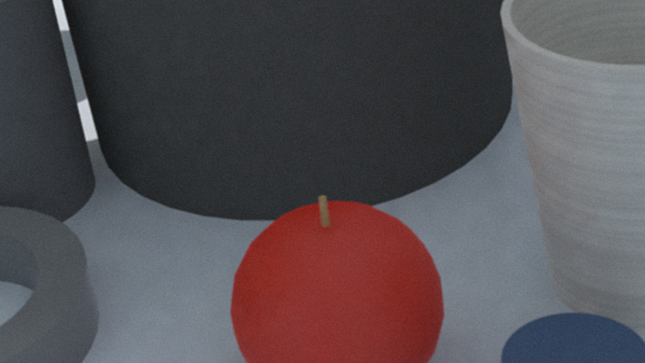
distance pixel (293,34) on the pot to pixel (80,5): 95mm
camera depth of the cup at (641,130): 402mm
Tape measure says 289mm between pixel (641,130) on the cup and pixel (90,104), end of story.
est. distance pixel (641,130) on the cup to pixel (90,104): 289mm
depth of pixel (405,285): 445mm
